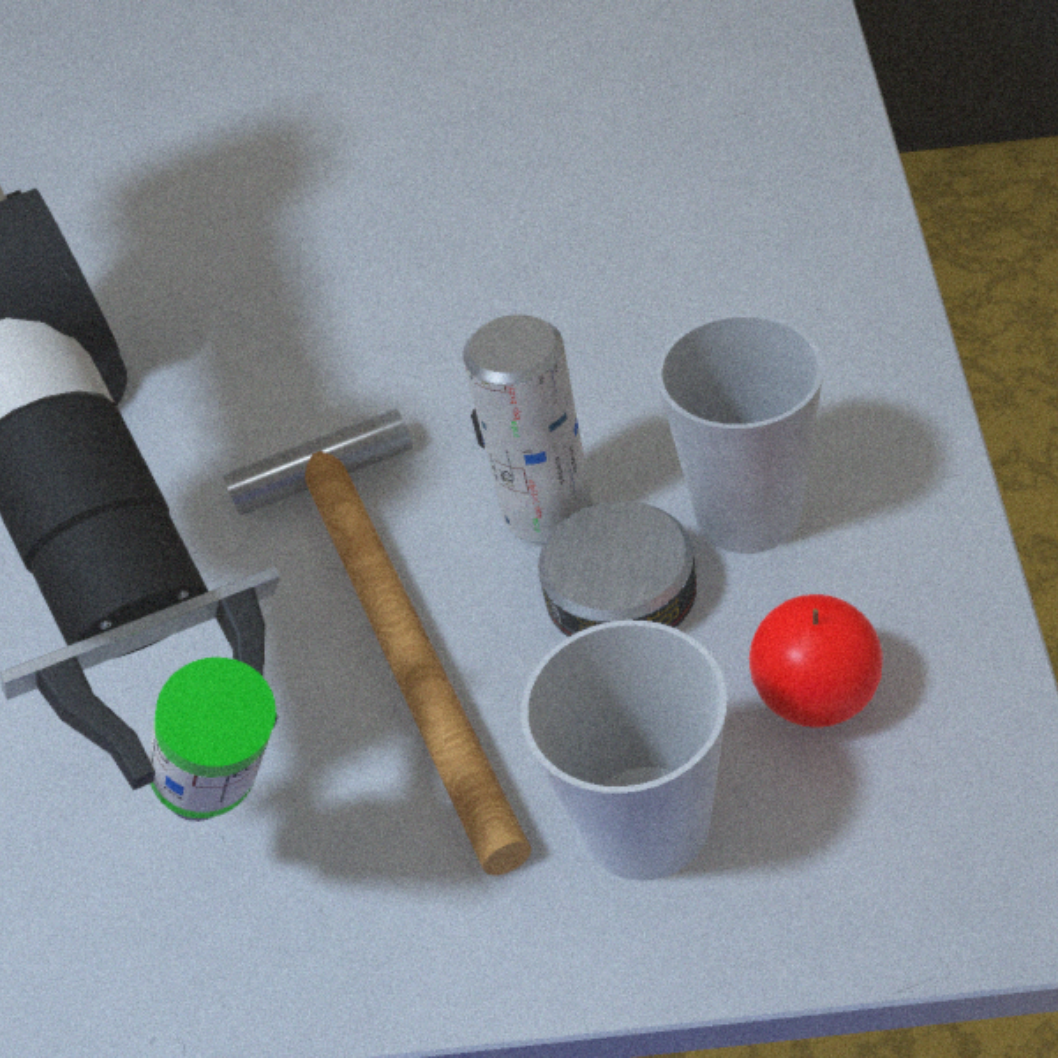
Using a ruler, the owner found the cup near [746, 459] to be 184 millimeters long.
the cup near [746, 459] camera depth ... 1060 millimeters
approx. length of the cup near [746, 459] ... 184 millimeters
